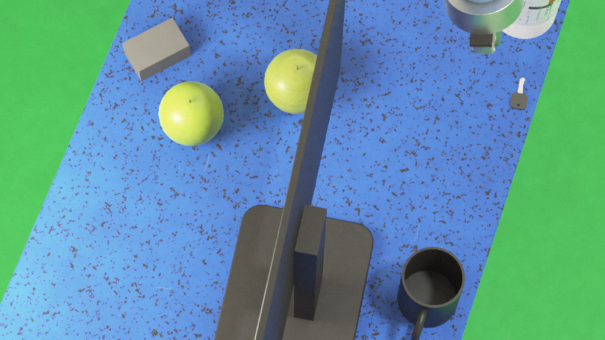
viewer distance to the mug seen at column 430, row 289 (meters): 2.08
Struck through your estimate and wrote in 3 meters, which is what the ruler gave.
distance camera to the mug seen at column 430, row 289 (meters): 3
